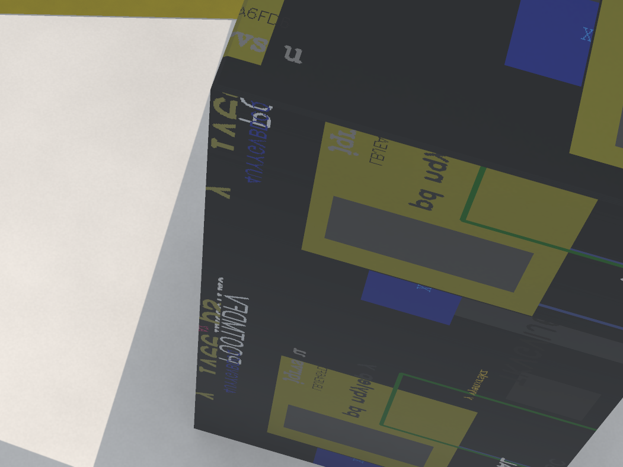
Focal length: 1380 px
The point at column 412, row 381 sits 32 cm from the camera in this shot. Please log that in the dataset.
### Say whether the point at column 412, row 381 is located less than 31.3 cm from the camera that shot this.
no

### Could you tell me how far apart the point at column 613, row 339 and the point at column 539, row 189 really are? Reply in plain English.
The direct distance between the point at column 613, row 339 and the point at column 539, row 189 works out to 5.3 cm.

